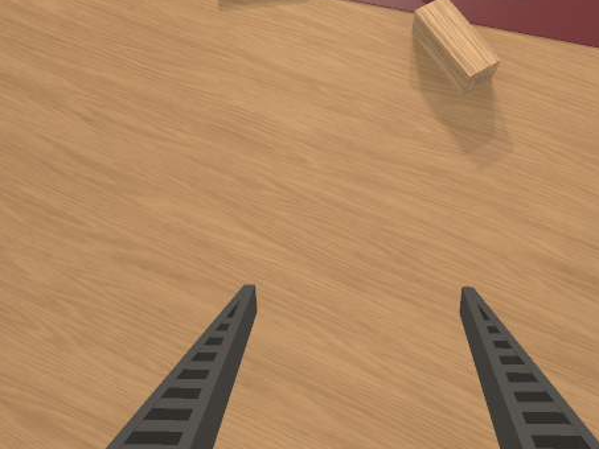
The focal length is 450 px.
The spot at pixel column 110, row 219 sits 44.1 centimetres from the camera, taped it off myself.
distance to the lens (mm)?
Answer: 441 mm.
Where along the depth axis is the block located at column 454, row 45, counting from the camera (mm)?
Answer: Roughly 404 mm.
